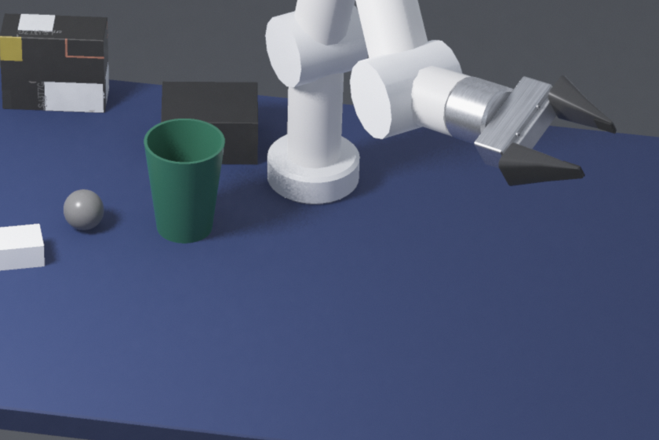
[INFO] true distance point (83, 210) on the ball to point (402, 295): 0.35 metres
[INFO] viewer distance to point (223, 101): 3.1 metres
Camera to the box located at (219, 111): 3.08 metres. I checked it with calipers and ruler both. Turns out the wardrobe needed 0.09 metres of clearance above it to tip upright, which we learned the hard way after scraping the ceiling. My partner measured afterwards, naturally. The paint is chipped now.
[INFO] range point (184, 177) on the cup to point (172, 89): 0.23 metres
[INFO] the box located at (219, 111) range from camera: 3.08 metres
